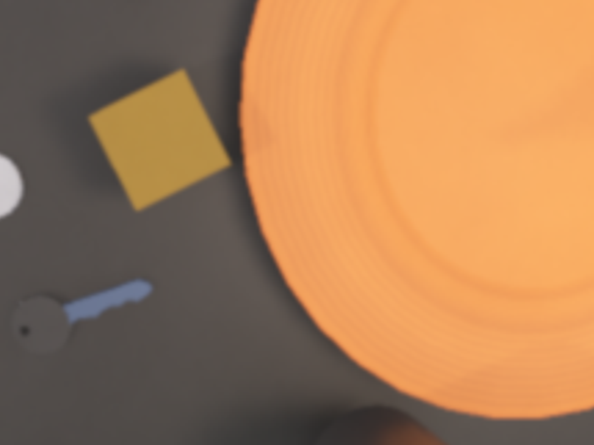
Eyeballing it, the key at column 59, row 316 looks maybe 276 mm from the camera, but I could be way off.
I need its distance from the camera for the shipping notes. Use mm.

about 318 mm

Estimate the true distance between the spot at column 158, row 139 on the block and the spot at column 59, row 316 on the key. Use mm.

about 83 mm

